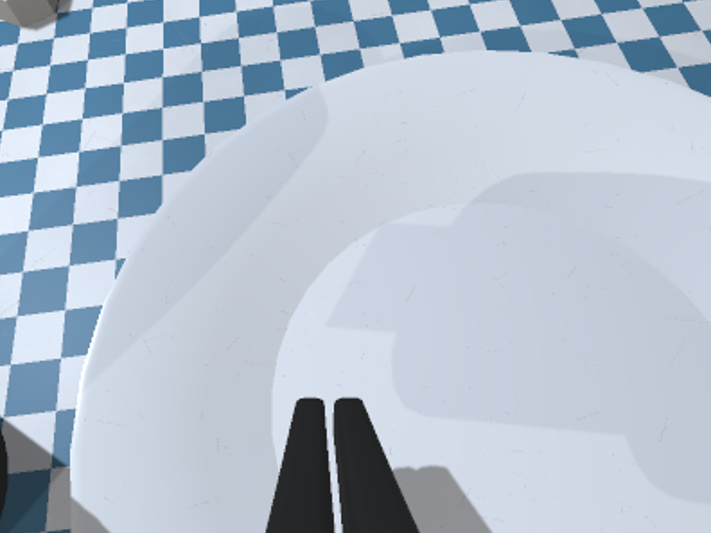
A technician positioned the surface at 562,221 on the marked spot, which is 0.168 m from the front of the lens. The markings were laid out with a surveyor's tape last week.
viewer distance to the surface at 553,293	0.158 m
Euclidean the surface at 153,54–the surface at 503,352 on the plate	0.172 m
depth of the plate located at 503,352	0.15 m
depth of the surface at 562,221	0.168 m
